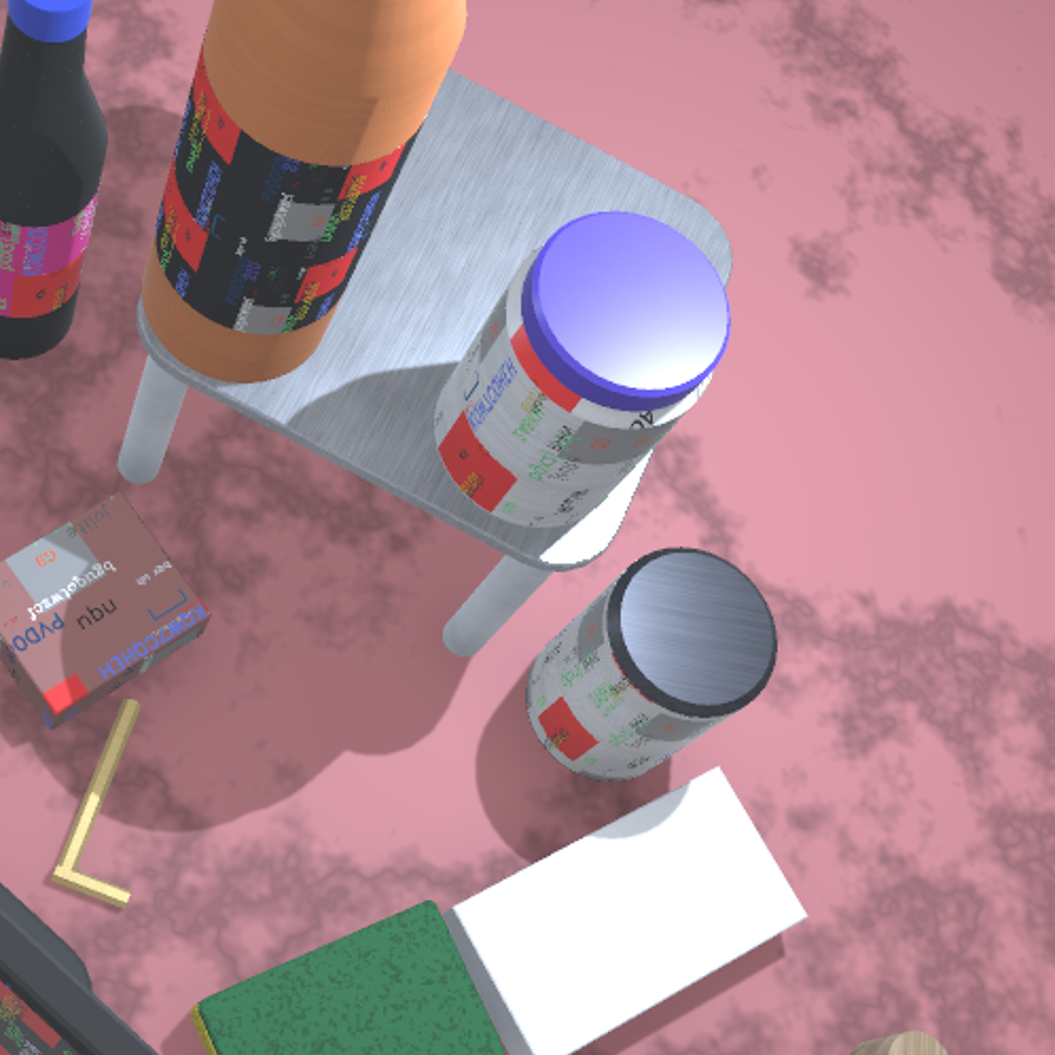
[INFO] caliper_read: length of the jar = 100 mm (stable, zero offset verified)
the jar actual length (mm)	100
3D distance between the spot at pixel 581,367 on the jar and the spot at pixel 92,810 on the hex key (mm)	228
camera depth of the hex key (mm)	597
